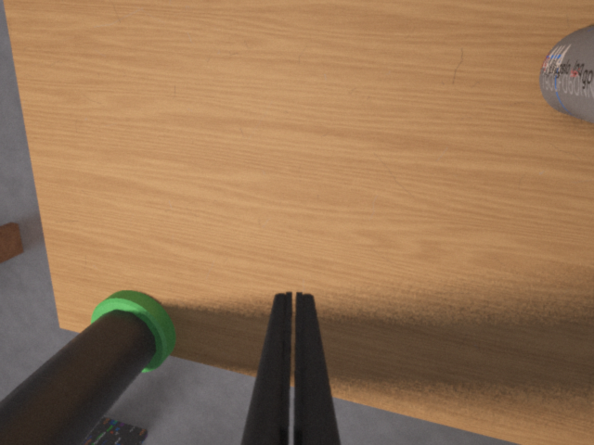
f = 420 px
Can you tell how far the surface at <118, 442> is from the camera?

Looks like 184.9 cm.

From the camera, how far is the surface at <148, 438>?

It's about 194.3 cm away.

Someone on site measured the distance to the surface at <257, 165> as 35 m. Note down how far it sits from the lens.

About 34.7 cm, going by the photo. Is 35 m a typo?

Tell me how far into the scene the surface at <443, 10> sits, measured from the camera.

It's roughly 27.4 cm from the lens.

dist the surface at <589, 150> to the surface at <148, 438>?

My estimate is 216.3 cm.

